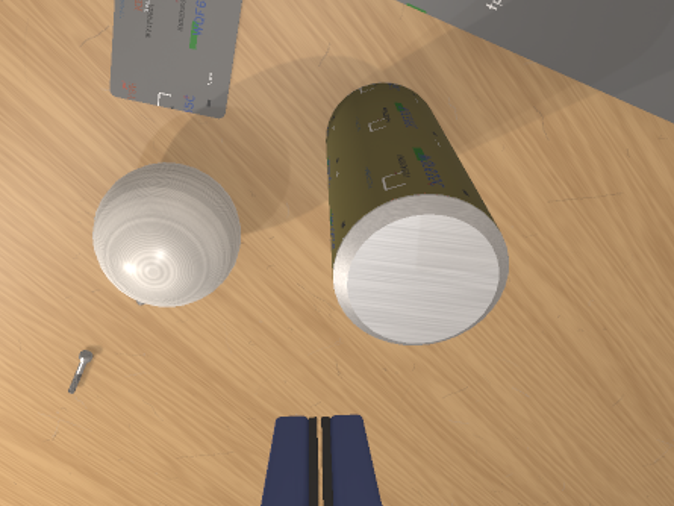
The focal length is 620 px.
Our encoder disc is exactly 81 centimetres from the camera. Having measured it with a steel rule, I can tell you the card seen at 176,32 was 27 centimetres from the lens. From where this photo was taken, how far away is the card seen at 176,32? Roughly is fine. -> The answer is 27 centimetres.
